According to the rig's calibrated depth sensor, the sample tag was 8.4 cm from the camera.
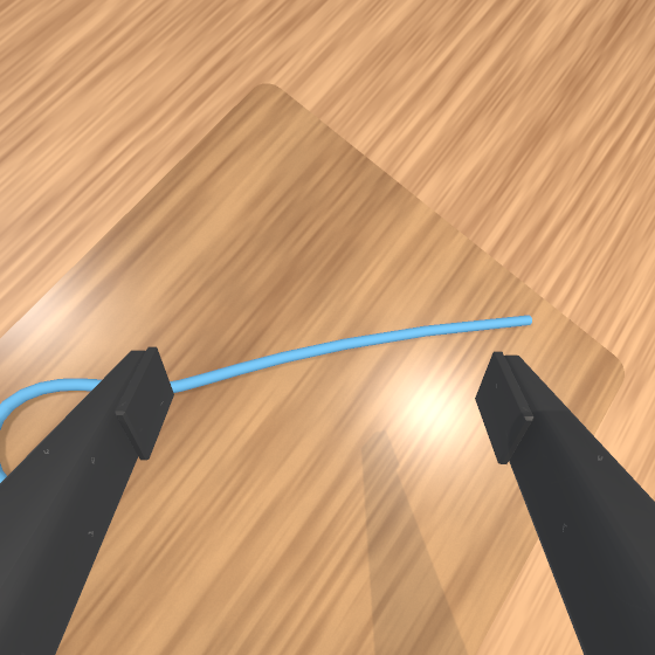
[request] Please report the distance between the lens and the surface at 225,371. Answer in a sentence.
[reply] The distance between the lens and the surface at 225,371 is 19.5 cm.
